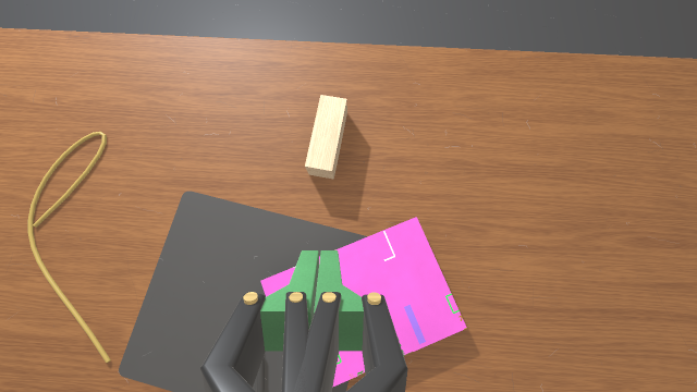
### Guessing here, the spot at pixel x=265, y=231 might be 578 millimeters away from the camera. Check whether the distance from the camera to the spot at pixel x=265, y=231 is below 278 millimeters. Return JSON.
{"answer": false}

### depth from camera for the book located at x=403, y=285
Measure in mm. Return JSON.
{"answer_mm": 380}

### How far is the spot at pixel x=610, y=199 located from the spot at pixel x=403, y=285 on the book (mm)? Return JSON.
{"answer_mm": 291}

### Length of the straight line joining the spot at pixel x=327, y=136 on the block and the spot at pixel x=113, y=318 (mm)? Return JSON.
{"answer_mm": 341}

